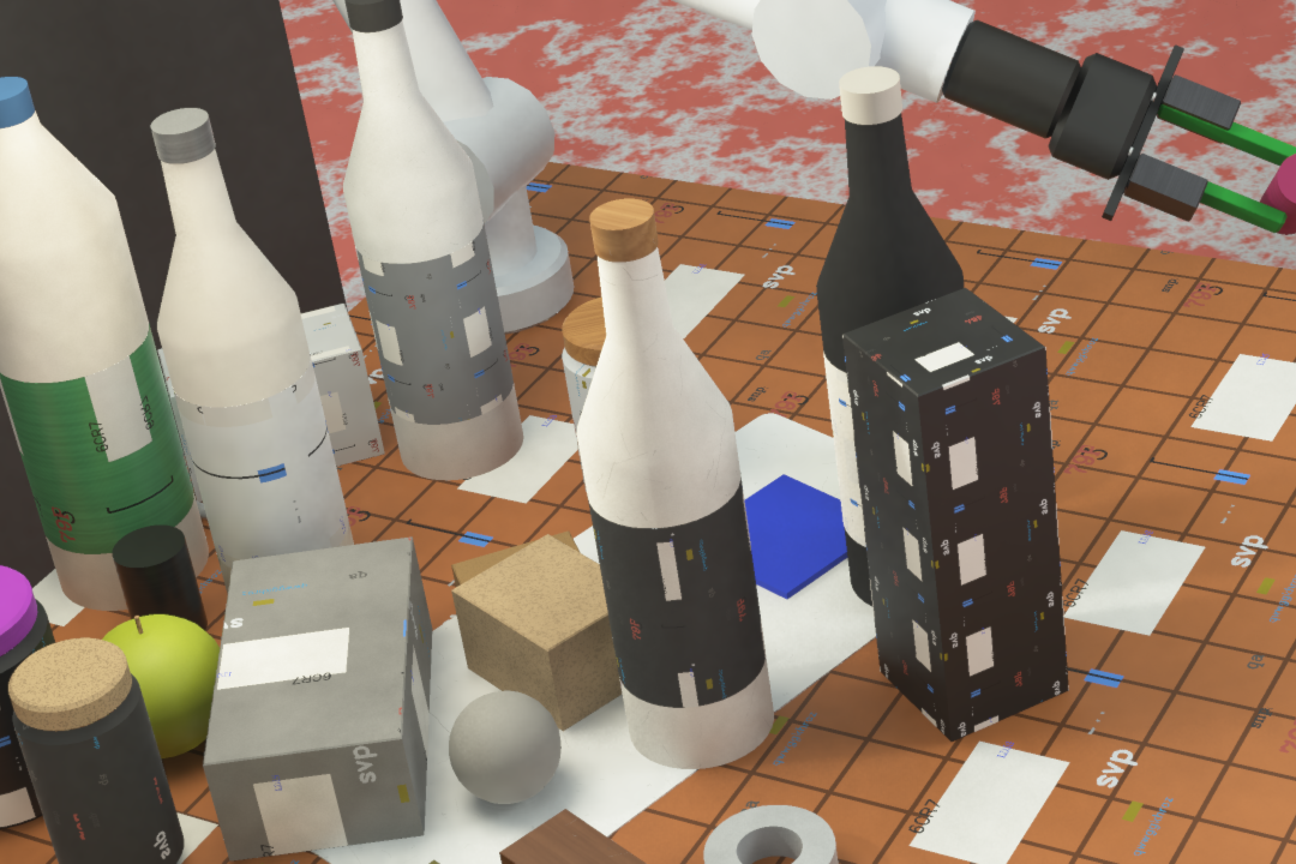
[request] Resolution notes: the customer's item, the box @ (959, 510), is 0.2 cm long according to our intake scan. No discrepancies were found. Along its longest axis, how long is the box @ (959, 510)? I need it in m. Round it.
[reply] Roughly 0.2m. The 0.2 cm figure must have the wrong number or unit.
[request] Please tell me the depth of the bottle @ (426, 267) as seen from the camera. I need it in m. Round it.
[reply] 1.6m
